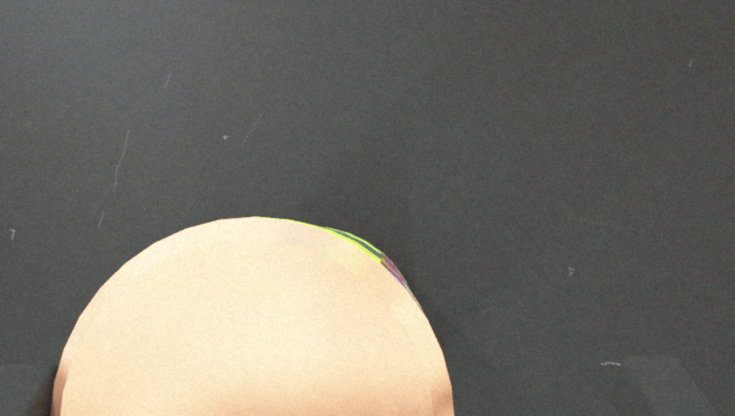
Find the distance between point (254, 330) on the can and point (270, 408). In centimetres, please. The vector from point (254, 330) on the can to point (270, 408) has a length of 1.4 centimeters.
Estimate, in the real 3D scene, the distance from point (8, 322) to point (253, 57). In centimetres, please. Measured in 3D, the distance from point (8, 322) to point (253, 57) is 13.6 centimeters.
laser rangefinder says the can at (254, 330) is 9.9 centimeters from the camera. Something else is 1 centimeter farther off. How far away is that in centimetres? That comes to 10.9 centimeters.
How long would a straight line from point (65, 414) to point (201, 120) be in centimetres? From point (65, 414) to point (201, 120) it is 13.3 centimeters.
